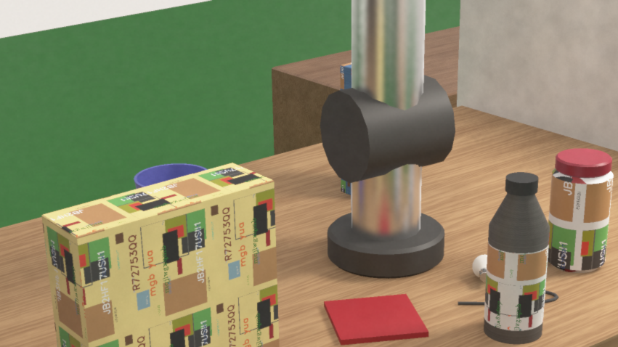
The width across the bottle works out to 2.2 inches.
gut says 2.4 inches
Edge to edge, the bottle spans 2.2 inches.
